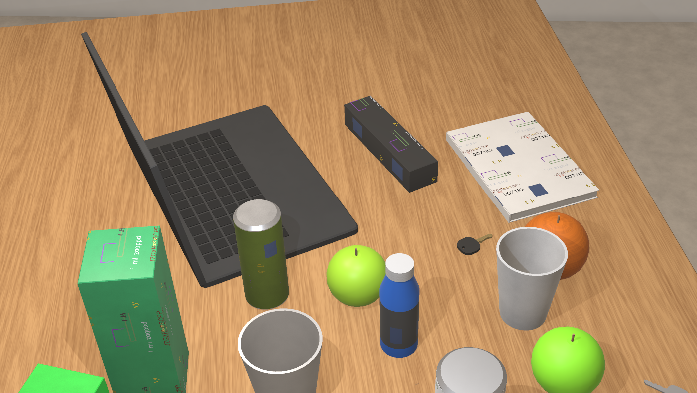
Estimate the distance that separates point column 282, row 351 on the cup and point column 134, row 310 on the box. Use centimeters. 17.8 cm.
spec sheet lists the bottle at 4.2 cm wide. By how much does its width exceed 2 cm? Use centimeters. 2.2 cm.
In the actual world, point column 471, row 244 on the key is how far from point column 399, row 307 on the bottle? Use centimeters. 22 cm.
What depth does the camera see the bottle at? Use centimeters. 94.8 cm.
